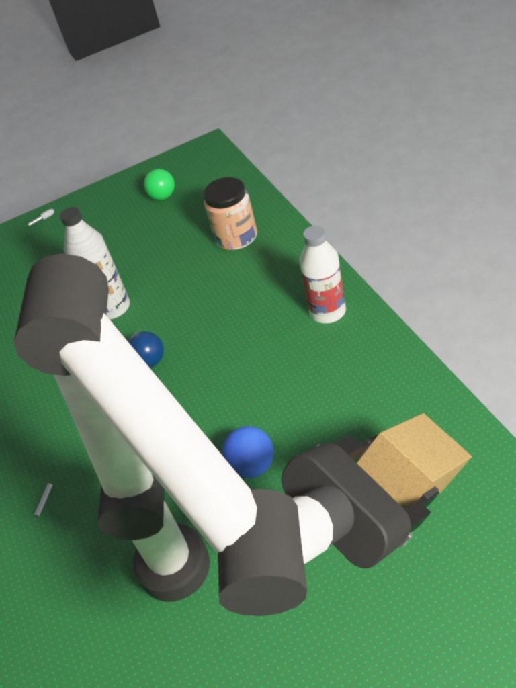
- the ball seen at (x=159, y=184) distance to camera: 56.6 inches
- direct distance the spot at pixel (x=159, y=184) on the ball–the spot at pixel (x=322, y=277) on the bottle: 18.3 inches
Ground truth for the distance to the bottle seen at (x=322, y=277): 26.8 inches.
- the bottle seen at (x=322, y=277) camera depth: 26.8 inches
